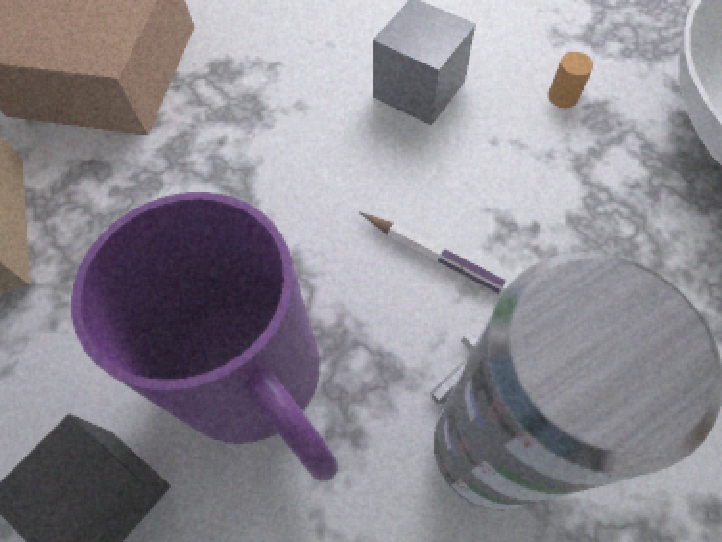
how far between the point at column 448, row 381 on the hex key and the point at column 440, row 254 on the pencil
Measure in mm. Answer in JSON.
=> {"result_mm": 66}
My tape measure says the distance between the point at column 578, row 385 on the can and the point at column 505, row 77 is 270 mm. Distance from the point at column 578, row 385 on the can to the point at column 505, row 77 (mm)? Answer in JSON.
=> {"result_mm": 270}
